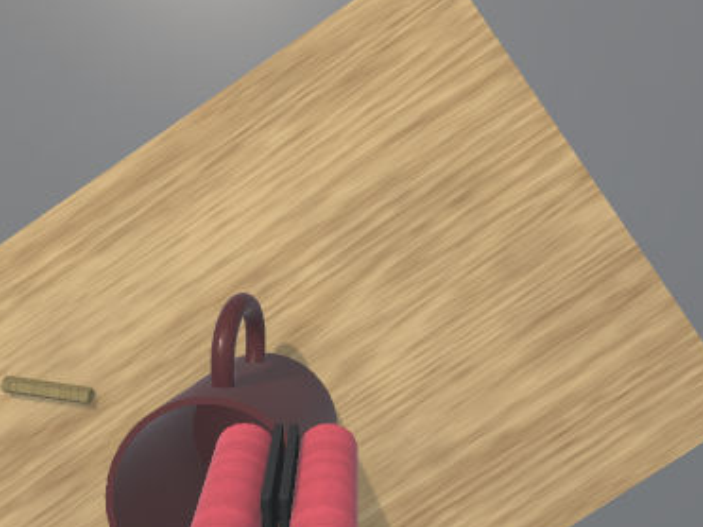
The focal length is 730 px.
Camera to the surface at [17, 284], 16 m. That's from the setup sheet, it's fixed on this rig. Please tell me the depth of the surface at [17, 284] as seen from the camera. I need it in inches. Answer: It looks closer to 16.1in, so I'd double-check that 16 m.
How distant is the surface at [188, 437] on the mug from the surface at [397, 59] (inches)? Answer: 9.1in.
